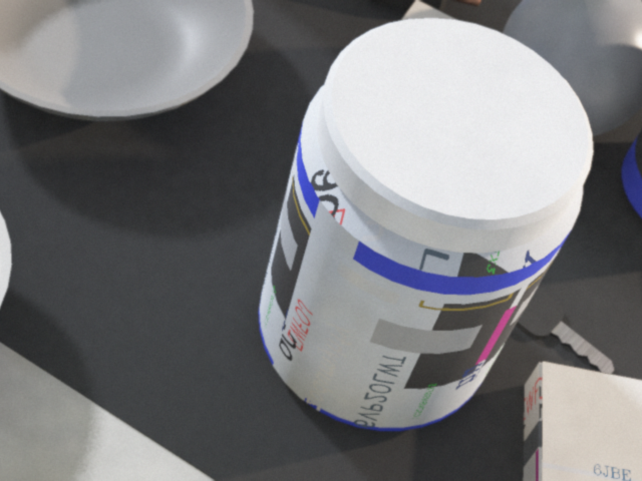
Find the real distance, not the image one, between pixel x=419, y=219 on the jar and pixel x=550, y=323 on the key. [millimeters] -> 149 mm
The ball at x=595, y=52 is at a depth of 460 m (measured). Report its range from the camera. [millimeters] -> I think there's been a mix-up: it looks like 457 mm, not 460 m.
